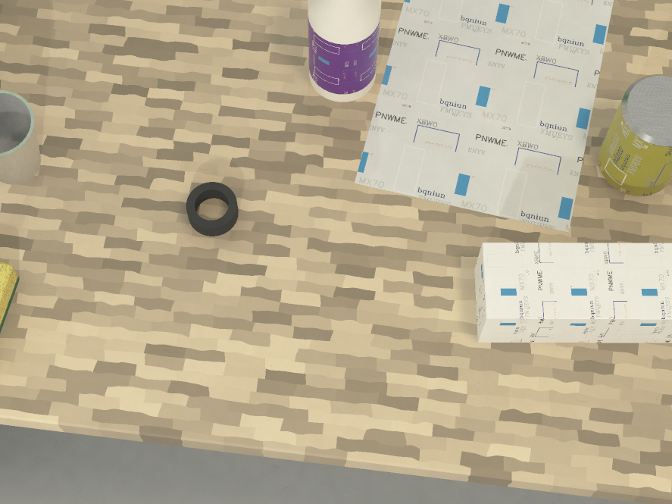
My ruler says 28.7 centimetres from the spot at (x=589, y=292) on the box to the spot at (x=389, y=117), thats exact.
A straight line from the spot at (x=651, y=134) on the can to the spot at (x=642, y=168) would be 5.3 centimetres long.
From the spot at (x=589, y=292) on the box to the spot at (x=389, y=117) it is 28.7 centimetres.
